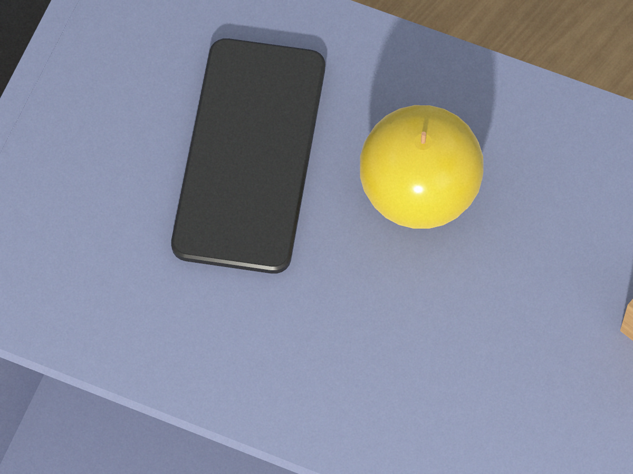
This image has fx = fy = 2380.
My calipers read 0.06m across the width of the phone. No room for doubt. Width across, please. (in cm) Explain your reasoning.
Physical span: about 6.0 cm (from the question)
Answer: 6.0 cm
